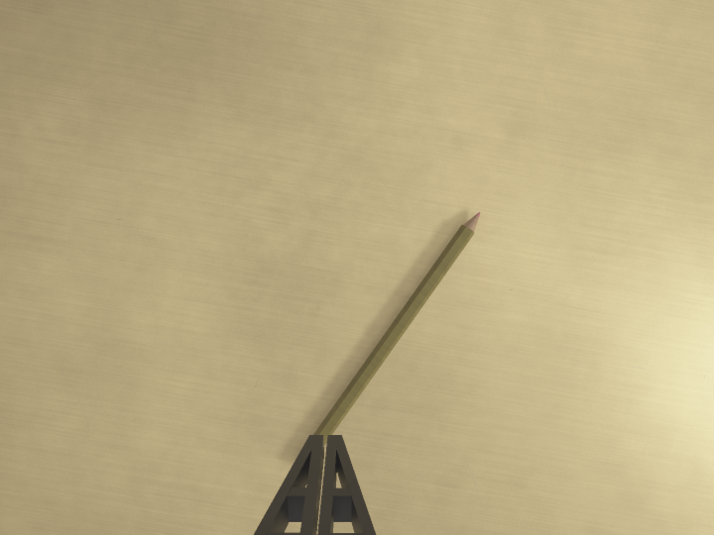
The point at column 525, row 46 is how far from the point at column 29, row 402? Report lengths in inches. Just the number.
11.5
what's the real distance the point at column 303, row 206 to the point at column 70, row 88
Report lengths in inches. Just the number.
4.9
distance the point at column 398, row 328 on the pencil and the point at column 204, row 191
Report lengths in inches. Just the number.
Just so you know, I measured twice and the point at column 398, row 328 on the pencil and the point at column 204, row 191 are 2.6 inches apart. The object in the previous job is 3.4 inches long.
2.6
